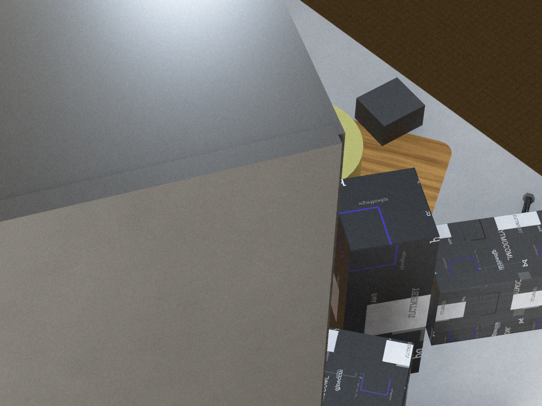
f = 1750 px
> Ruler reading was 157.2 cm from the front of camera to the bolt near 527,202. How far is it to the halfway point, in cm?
78.6 cm.
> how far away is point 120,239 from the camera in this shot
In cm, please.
76.1 cm.
